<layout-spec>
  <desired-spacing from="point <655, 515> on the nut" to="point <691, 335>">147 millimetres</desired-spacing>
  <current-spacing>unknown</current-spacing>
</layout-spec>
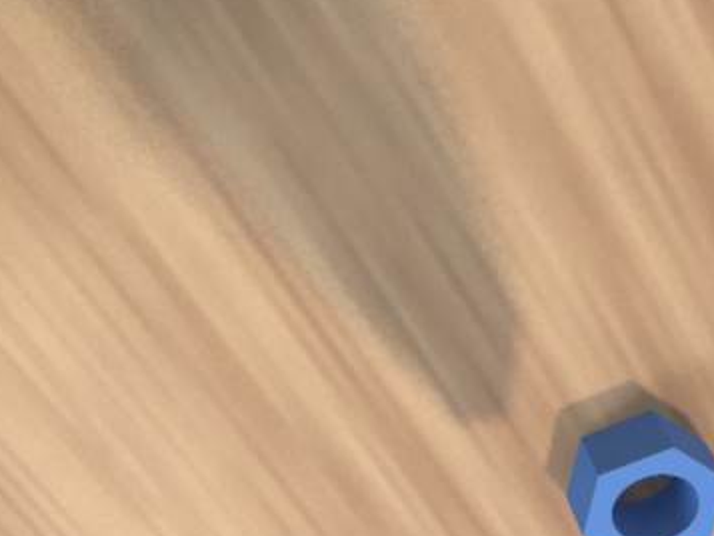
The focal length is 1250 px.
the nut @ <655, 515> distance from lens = 164 millimetres.
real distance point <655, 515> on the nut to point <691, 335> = 25 millimetres.
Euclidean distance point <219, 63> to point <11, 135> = 24 millimetres.
